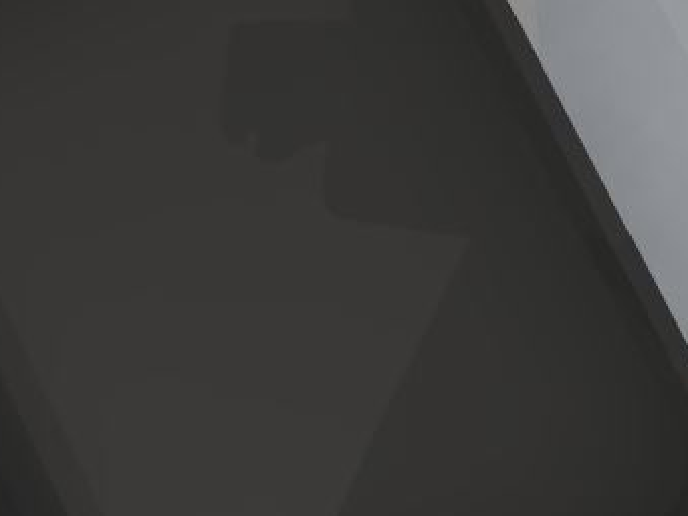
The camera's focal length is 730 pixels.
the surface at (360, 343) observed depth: 0.199 m
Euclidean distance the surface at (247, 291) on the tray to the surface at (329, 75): 0.063 m
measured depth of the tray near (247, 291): 0.203 m
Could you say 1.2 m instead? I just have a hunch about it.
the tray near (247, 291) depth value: 0.203 m
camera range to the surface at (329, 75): 0.204 m
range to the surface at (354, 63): 0.203 m
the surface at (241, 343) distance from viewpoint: 0.202 m
